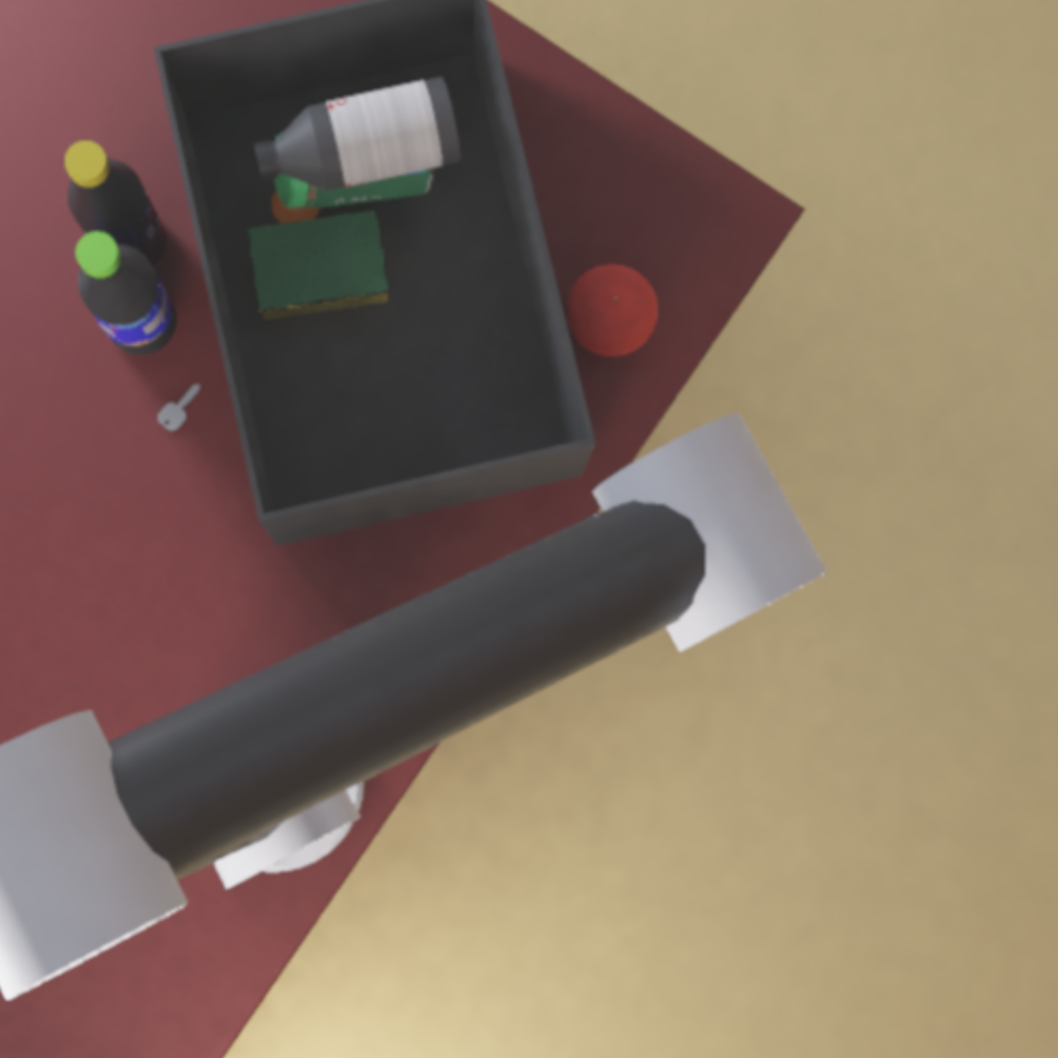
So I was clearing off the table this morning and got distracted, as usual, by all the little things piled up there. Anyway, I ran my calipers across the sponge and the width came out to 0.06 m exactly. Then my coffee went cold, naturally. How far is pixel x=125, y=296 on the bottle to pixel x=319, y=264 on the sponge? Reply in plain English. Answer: The distance from pixel x=125, y=296 on the bottle to pixel x=319, y=264 on the sponge is 0.16 m.
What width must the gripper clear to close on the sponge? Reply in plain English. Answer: The true width of the sponge is 0.06 m.
